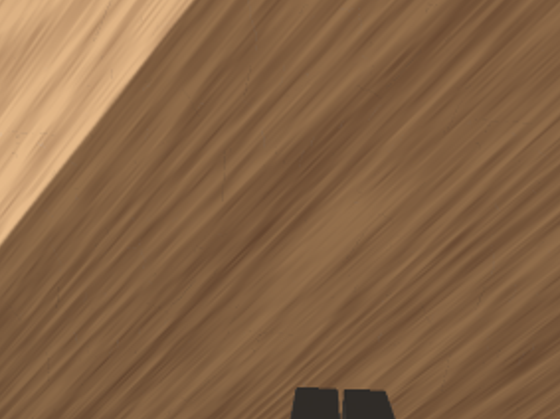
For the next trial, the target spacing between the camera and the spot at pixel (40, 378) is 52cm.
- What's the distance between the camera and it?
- 41.4cm
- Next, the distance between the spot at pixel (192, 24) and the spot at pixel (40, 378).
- 23.4cm
